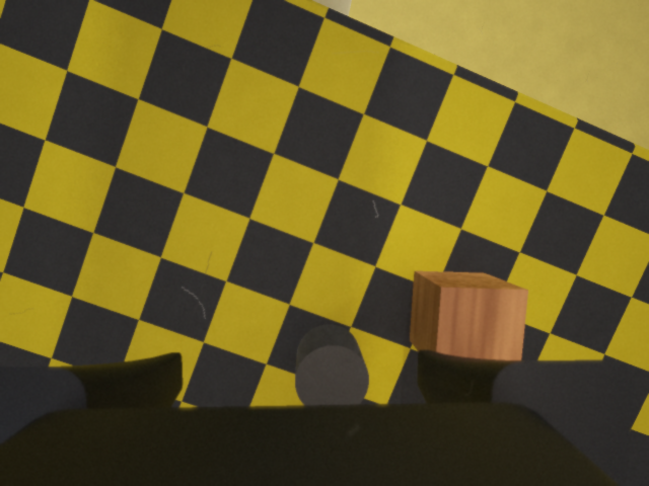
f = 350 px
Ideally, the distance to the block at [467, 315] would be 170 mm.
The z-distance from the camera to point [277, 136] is 149 mm.
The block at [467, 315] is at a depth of 128 mm.
